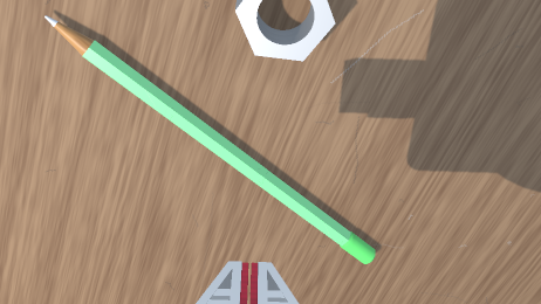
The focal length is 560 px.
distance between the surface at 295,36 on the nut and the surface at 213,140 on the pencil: 5 cm
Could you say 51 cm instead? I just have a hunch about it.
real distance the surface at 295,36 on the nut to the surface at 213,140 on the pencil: 5 cm
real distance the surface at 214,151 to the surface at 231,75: 3 cm
